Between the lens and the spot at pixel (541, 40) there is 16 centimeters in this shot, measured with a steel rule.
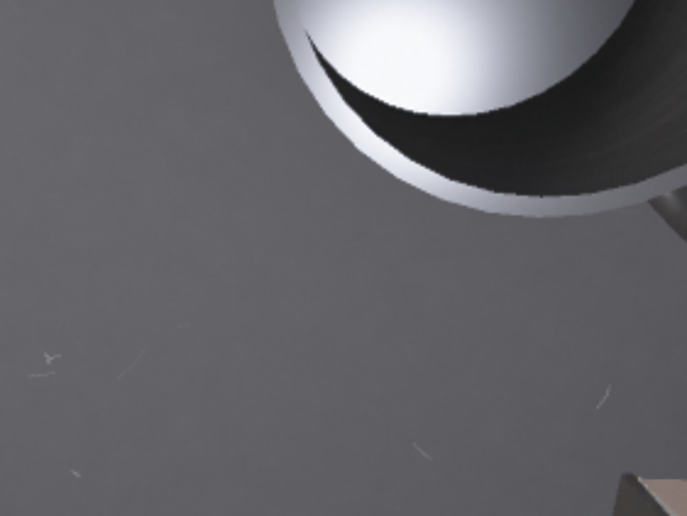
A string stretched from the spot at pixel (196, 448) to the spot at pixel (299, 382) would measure 2.6 centimeters.
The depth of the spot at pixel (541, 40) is 16 centimeters.
